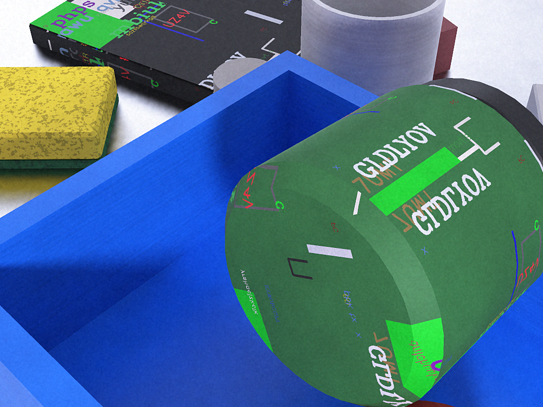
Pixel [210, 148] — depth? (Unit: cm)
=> Estimated at 35.2 cm.
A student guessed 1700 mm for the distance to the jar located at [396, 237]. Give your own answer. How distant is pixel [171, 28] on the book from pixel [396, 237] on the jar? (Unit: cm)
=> roughly 34.3 cm
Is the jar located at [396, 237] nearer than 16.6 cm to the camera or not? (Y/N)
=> N
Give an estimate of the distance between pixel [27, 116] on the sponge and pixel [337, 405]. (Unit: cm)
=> About 23.6 cm apart.
